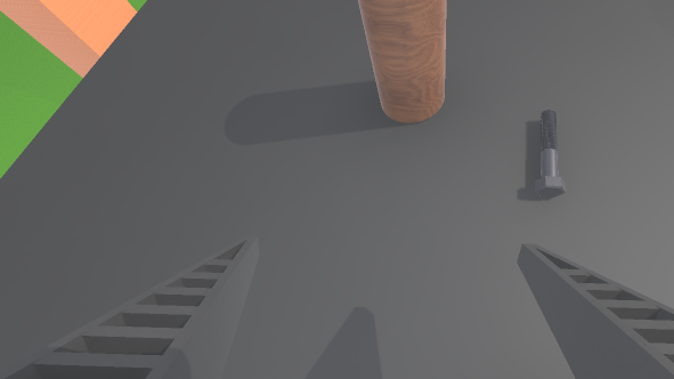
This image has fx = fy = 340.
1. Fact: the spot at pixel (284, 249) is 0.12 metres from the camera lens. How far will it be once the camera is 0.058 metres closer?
0.062 metres.
